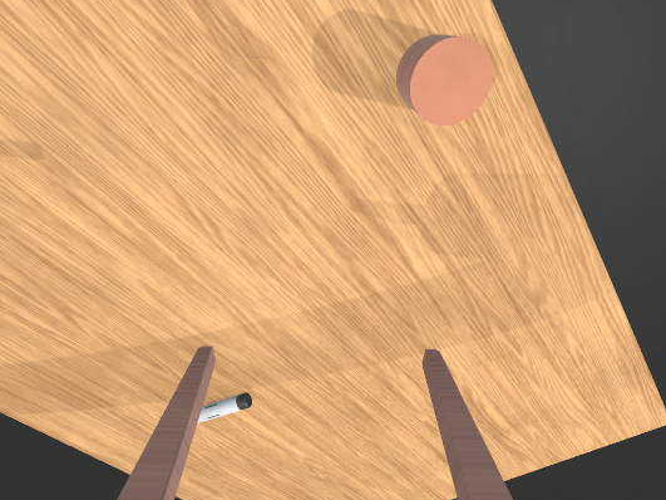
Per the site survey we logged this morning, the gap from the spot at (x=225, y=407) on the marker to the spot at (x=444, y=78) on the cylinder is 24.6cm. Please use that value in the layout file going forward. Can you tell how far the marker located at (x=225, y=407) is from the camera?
26cm.
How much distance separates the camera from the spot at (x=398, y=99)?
The depth is 16.6cm.
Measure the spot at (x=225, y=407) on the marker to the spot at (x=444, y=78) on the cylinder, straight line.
Straight line: 24.6cm.
